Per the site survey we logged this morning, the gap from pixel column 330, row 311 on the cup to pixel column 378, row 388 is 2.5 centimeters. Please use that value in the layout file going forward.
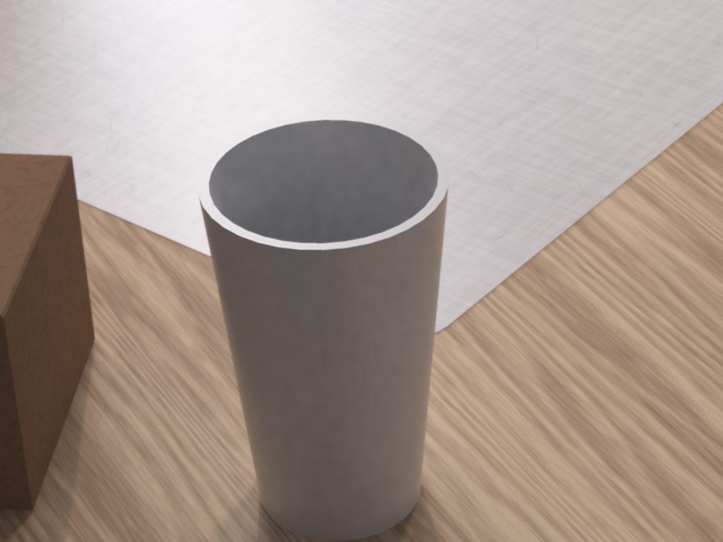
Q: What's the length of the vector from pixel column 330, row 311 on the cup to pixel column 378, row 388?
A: 2.5 centimeters
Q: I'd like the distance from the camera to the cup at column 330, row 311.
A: 46.6 centimeters
